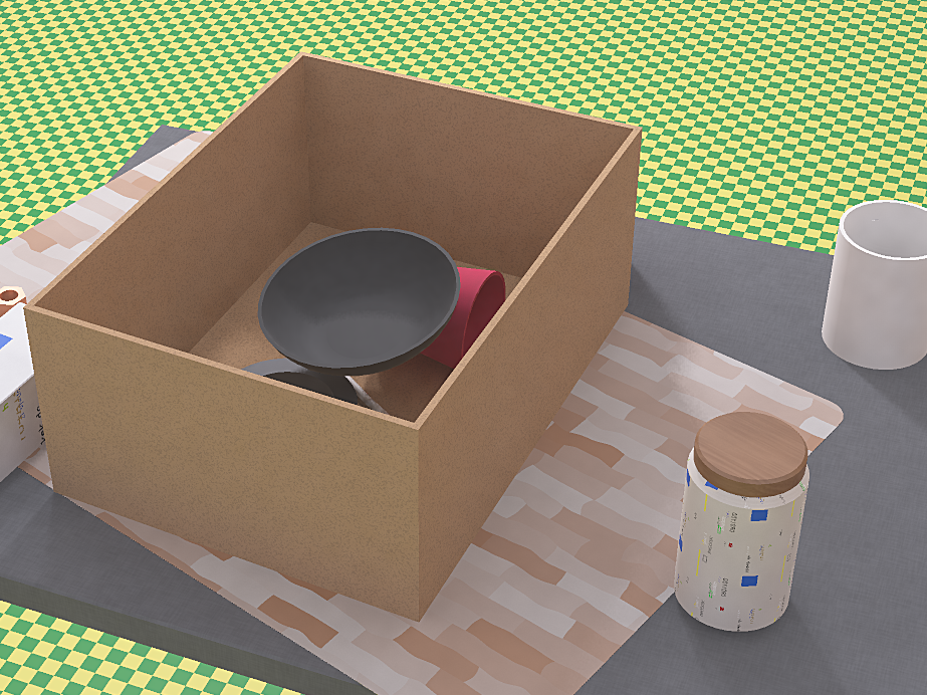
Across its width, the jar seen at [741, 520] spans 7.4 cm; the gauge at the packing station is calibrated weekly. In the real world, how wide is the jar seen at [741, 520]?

7.4 cm

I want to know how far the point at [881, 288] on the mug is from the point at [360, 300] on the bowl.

About 39.5 cm

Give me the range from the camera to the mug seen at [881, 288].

About 137.3 cm

